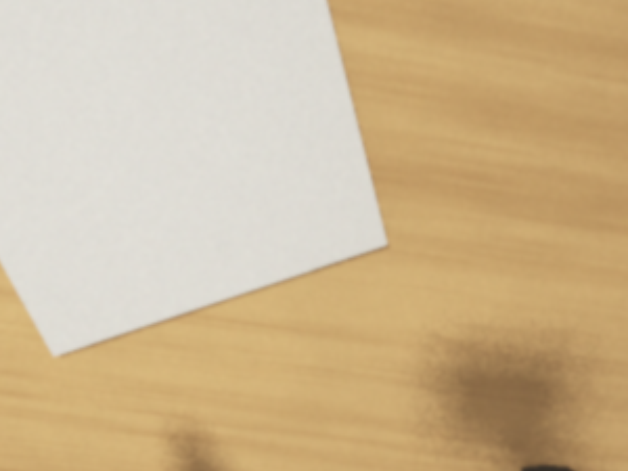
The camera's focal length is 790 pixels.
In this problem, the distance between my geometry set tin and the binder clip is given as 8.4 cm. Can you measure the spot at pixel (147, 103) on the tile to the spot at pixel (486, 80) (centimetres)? Looks like 9 cm.
